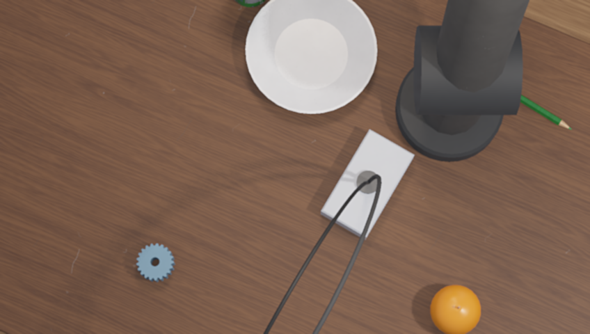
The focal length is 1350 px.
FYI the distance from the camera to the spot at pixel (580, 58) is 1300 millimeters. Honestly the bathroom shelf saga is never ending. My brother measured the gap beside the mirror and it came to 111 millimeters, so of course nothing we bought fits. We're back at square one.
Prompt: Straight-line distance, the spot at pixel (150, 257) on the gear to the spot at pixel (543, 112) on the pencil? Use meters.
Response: Roughly 0.39 metres

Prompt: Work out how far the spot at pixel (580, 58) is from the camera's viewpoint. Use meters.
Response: 1.3 metres

